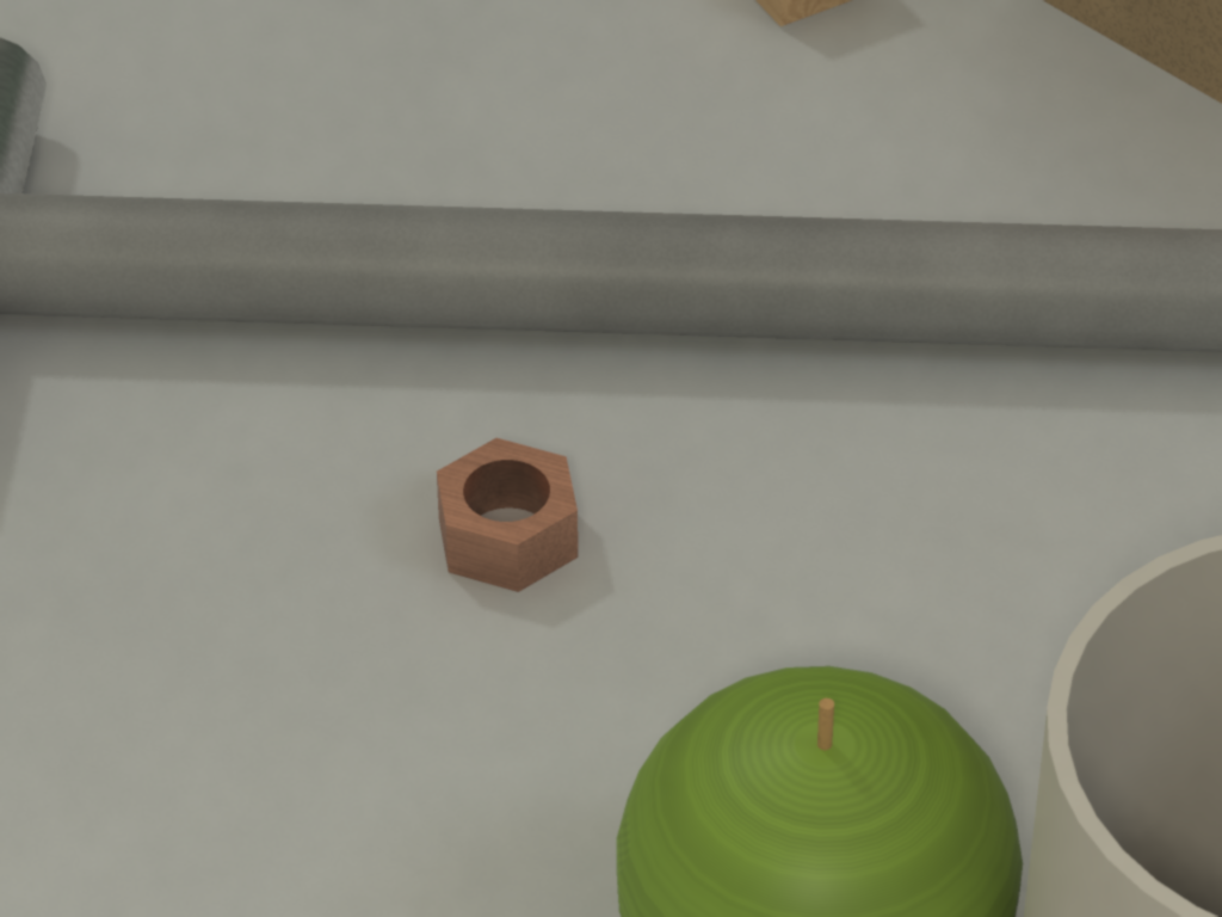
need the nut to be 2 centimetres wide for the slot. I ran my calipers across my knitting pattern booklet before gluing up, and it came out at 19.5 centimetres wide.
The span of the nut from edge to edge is 2.6 centimetres.
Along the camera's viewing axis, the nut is 79.1 centimetres out.
